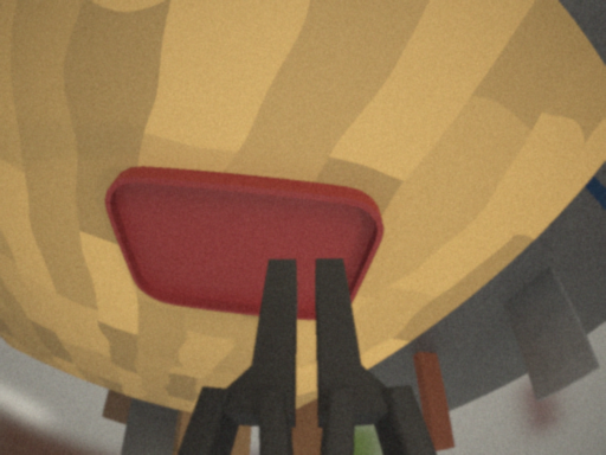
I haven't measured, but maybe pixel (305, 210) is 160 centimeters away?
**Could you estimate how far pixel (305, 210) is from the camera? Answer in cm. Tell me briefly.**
The distance from the camera to pixel (305, 210) is 20.6 centimetres.

